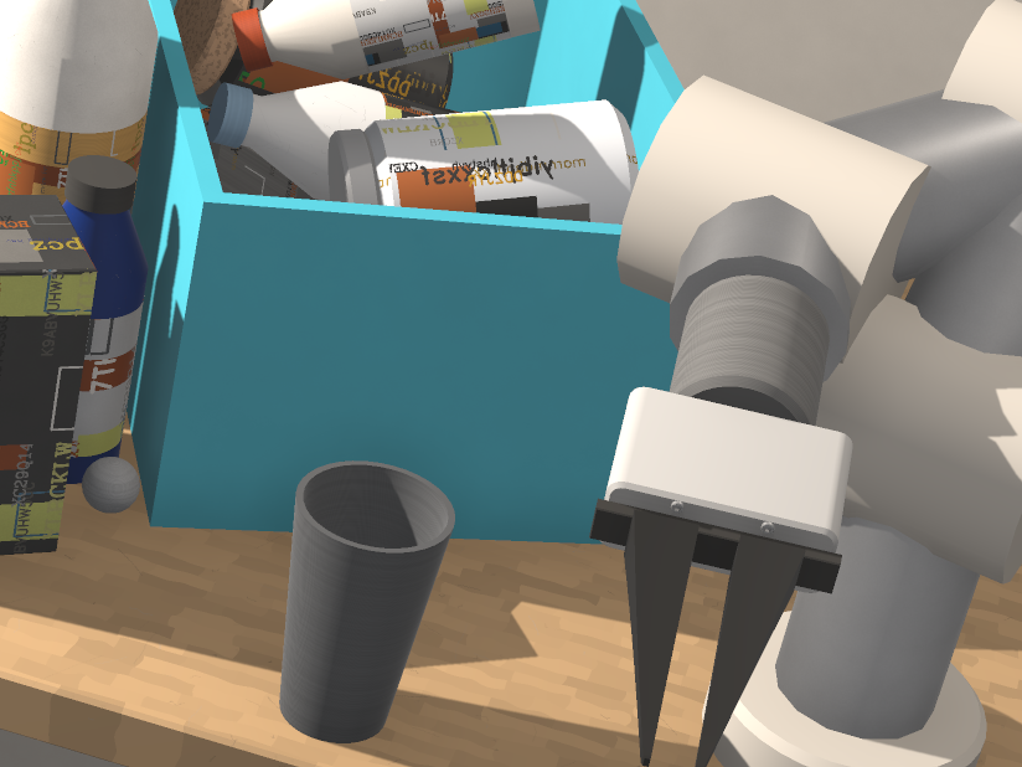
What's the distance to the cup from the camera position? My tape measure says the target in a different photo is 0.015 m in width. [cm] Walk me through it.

True size ≈ 5.6 cm
Edges: (289, 580), (419, 623)
Apparent size = √((419 − 289)² + (623 − 580)²) = 137 px
Focal length ≈ 3020 px
Depth = focal length × true size / apparent size = 3020 × 5.6 / 137 = 123.4 cm
